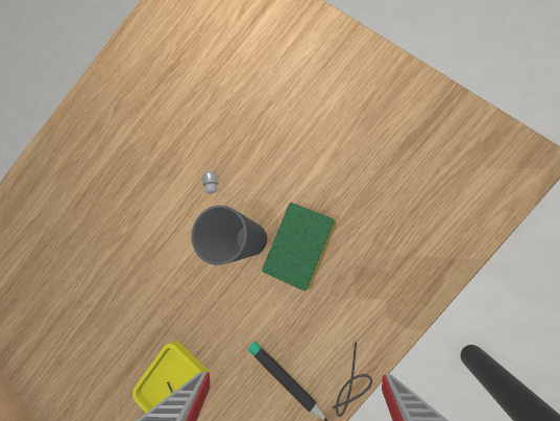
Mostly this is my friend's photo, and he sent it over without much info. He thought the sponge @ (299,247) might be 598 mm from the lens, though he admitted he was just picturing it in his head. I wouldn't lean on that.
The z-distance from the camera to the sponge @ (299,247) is 439 mm.
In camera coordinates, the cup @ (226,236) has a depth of 472 mm.
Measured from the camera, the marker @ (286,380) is 437 mm away.
